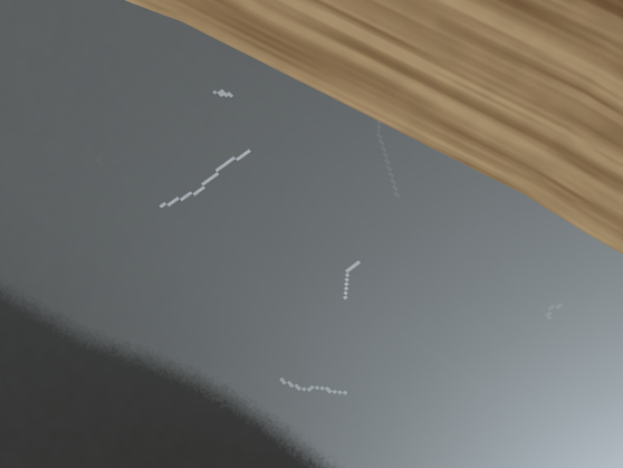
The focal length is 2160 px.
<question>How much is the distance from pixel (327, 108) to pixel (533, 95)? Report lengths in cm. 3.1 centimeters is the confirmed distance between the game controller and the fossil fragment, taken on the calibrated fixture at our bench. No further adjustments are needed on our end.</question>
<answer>19.6 cm.</answer>
